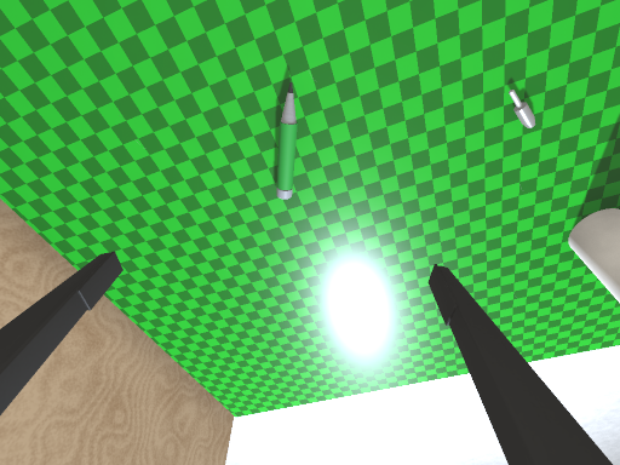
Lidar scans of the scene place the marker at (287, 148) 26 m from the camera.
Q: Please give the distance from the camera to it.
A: I think there's been a mix-up: it looks like 26.2 centimetres, not 26 m.
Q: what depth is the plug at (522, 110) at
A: Approximately 25.2 centimetres.
